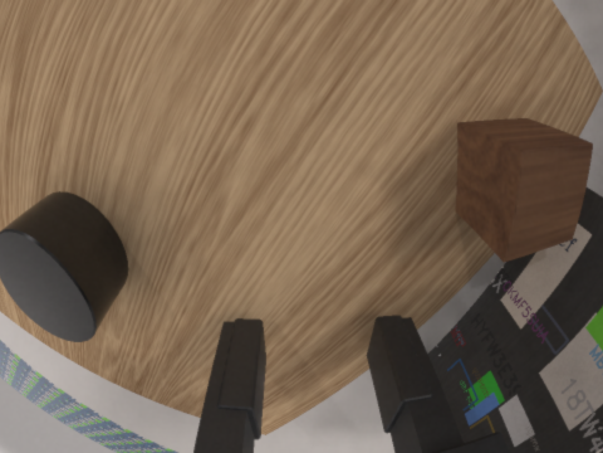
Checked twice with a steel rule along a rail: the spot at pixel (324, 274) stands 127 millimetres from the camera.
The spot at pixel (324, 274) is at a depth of 127 millimetres.
